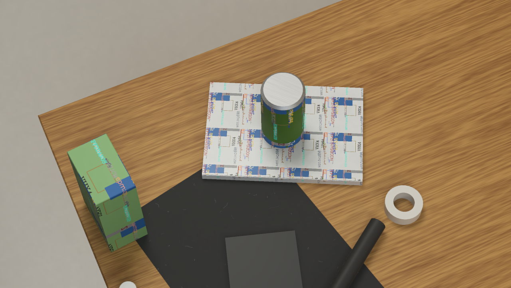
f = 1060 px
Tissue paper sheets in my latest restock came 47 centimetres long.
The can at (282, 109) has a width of 6 centimetres.
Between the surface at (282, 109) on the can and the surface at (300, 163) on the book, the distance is 12 centimetres.
